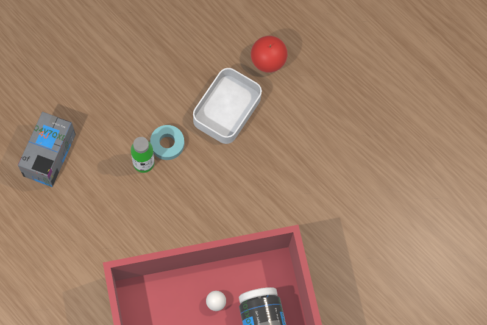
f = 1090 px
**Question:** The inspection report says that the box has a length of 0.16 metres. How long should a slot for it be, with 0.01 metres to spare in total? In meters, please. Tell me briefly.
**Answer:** Going by the figure you gave, it's 0.17 metres.

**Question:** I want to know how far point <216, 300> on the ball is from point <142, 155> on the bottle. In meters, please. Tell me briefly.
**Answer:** It comes to 0.37 metres.

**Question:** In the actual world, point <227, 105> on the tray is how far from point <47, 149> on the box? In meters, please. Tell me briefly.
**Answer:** It comes to 0.45 metres.

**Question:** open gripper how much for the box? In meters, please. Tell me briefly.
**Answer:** 0.1 metres wide.

